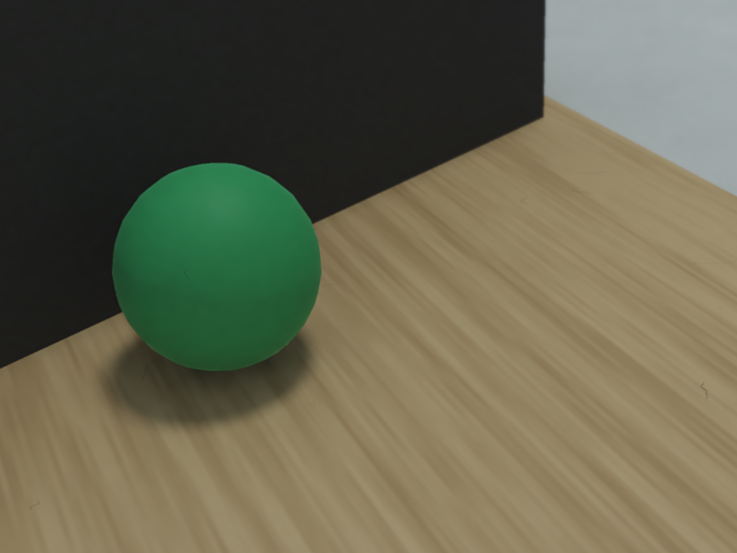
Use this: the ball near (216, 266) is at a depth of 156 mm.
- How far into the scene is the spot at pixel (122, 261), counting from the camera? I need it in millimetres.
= 162
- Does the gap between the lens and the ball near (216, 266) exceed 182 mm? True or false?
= False
